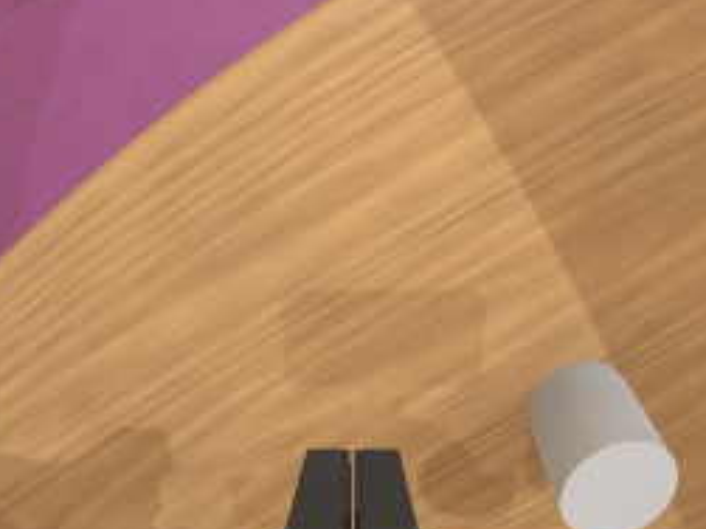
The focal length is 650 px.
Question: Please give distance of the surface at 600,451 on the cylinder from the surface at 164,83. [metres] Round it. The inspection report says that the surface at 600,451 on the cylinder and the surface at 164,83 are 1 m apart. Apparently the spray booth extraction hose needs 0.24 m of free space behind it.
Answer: 1 m

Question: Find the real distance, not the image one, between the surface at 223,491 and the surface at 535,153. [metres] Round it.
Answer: 0.19 m

